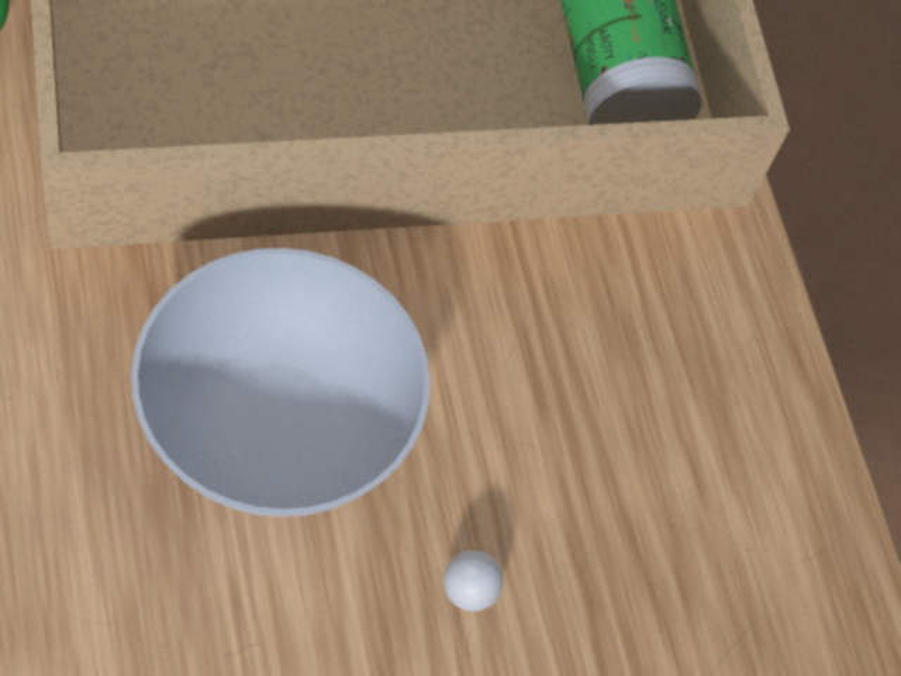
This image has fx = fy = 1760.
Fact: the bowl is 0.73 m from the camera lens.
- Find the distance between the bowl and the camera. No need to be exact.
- 0.73 m.
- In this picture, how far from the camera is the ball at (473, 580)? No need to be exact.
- 0.68 m.
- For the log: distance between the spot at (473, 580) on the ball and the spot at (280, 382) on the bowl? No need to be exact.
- 0.12 m.
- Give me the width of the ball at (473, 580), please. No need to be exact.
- 0.02 m.
